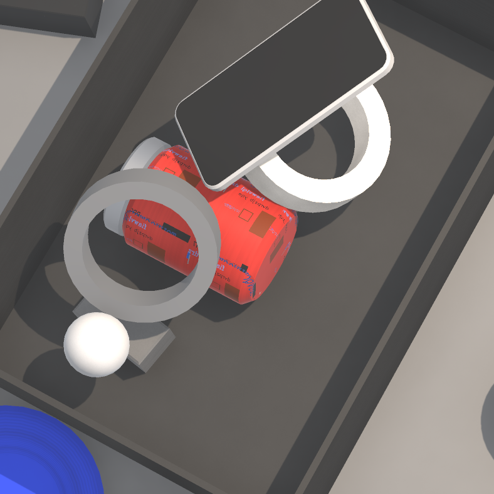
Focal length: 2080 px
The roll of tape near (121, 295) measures 0.3 ft across.
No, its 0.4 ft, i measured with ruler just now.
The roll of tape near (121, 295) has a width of 0.4 ft.
